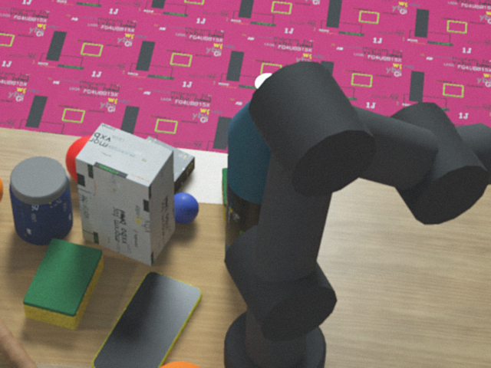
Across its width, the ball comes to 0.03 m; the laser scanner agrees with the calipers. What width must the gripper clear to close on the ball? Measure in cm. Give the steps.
Real span = 3.0 cm (given)
So the width is 3.0 cm.
